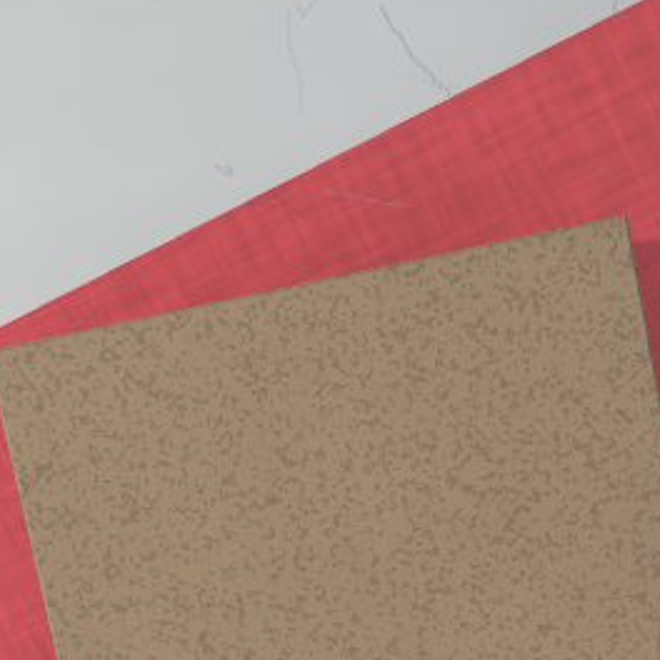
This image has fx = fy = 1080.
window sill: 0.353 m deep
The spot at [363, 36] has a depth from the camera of 0.267 m.
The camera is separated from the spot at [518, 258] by 0.212 m.
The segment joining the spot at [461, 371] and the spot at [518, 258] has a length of 0.024 m.
